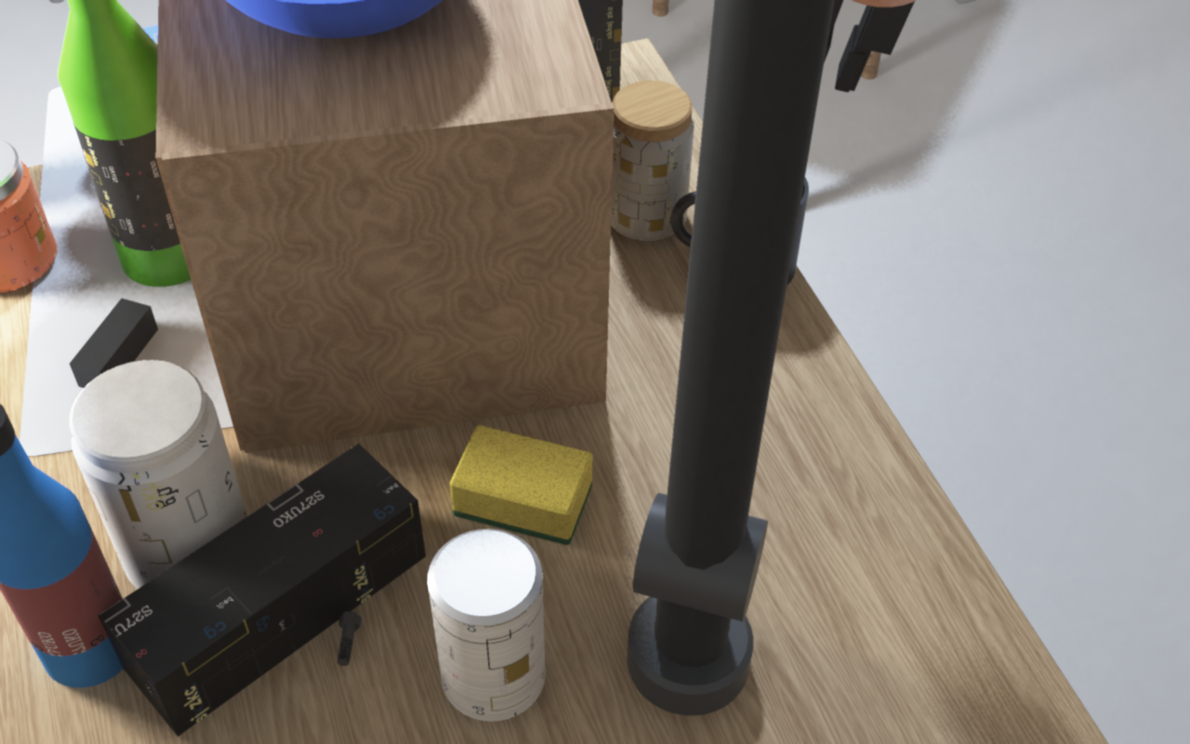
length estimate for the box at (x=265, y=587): 20.2 centimetres.
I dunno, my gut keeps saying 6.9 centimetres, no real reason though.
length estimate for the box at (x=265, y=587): 20.2 centimetres.
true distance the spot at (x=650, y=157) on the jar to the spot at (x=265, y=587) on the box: 45.1 centimetres.
